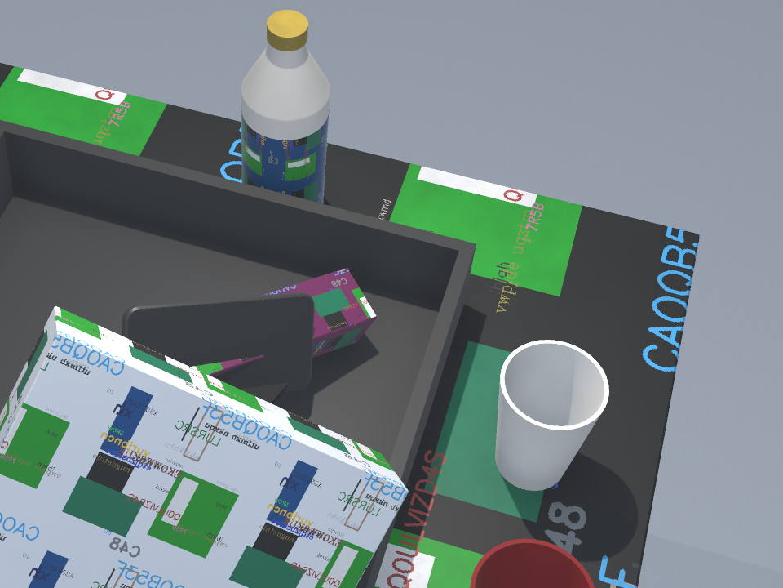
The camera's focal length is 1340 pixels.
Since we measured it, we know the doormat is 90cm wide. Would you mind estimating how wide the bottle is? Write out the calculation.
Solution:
Distance from the camera ≈ 100.7 cm
Edge pixels: (241, 103), (328, 108)
Apparent size = √((328 − 241)² + (108 − 103)²) = 87 px
Real size = distance from the camera × apparent size / focal length = 100.7 × 87 / 1340 = 6.5 cm
